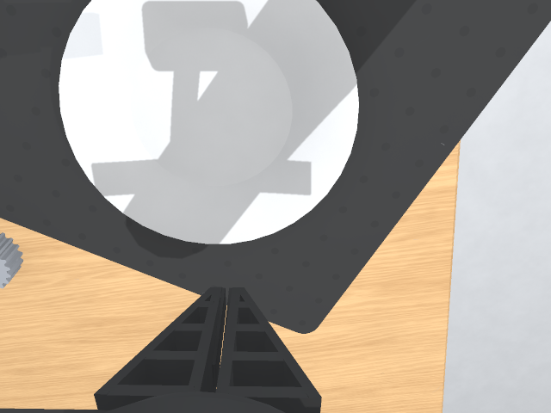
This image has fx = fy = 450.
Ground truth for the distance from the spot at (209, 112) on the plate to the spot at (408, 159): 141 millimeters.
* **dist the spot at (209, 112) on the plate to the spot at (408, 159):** 141 millimeters
